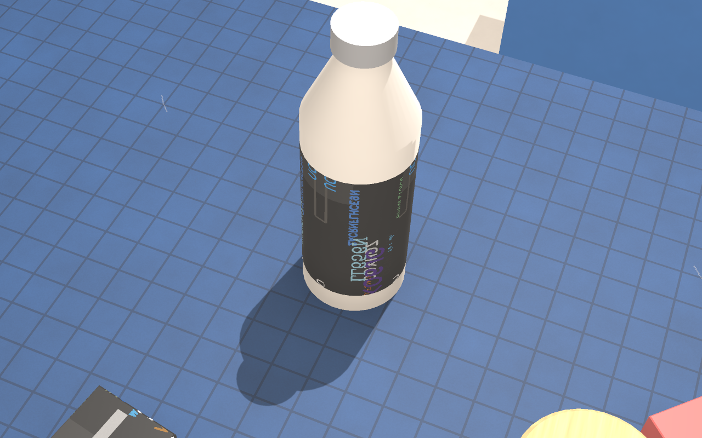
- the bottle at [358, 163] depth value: 452 mm.
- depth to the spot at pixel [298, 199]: 599 mm.
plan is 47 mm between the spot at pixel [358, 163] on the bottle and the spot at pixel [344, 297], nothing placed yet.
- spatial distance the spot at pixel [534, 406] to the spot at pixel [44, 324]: 271 mm.
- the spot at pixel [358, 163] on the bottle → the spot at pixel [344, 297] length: 112 mm.
